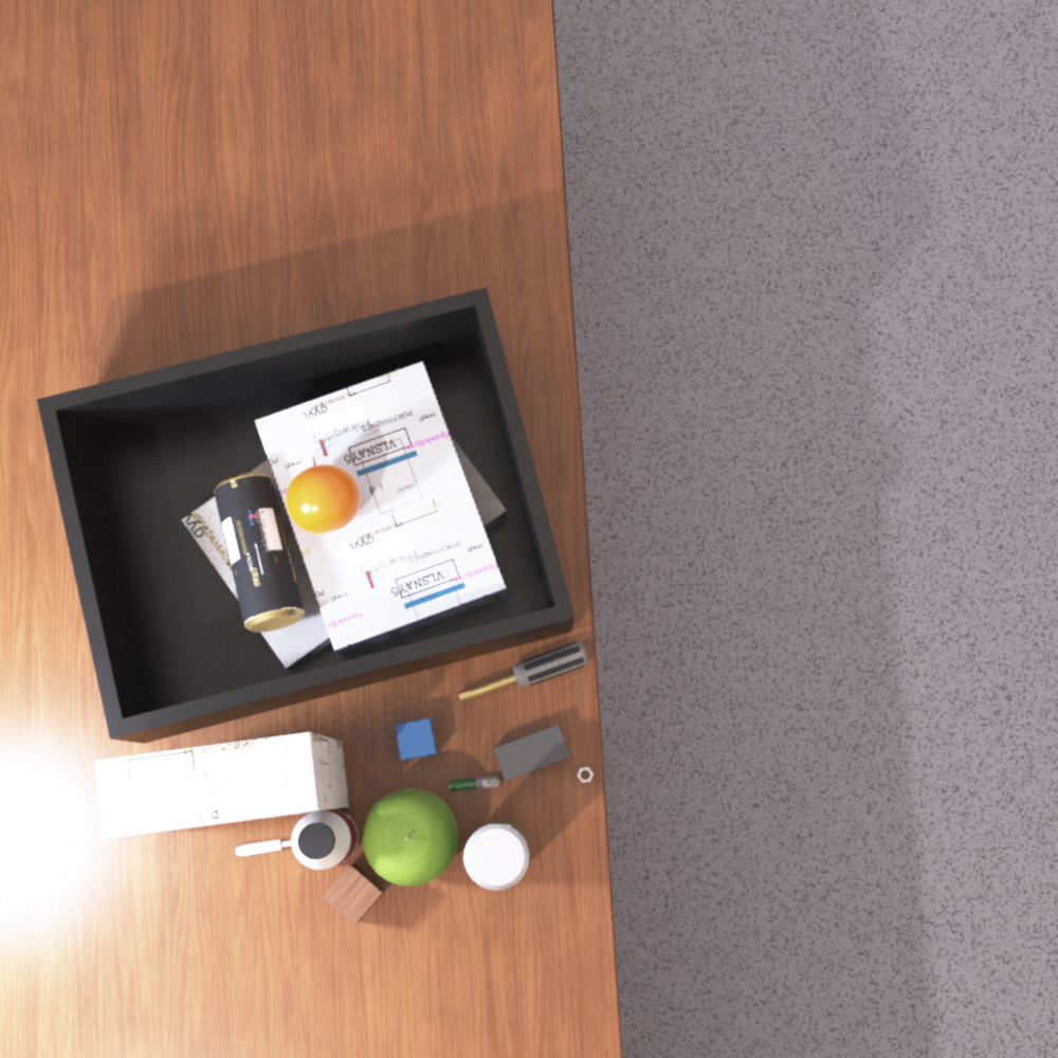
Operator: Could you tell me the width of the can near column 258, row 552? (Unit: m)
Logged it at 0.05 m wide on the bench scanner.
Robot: 0.05 m.
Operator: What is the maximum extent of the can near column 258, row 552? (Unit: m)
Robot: 0.14 m.
